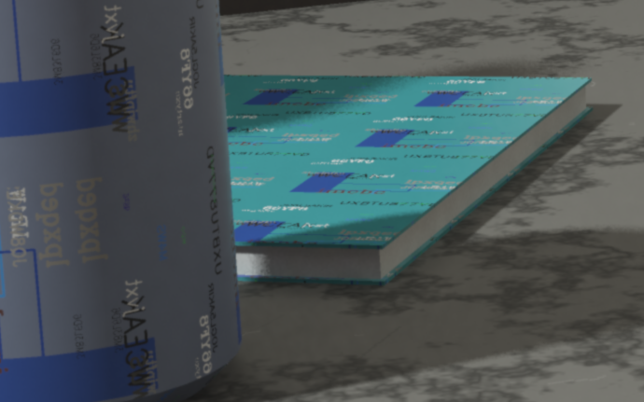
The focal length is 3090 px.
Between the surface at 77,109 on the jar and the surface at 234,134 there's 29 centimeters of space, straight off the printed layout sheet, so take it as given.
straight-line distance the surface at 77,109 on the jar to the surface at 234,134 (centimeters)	29
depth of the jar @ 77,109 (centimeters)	71.9
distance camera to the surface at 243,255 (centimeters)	87
